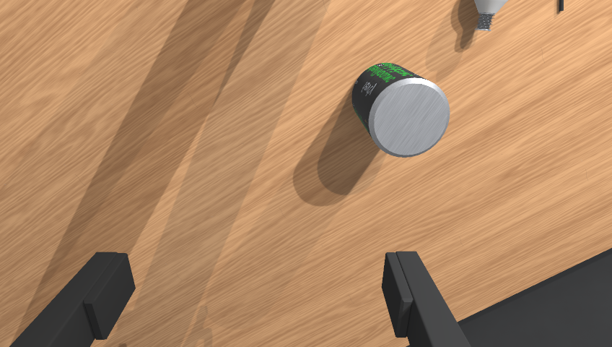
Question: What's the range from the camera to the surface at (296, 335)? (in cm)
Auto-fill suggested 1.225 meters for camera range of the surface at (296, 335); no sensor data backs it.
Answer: Approximately 57.9 centimeters

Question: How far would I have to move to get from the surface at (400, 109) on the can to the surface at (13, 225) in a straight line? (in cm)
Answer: Approximately 50.8 centimeters

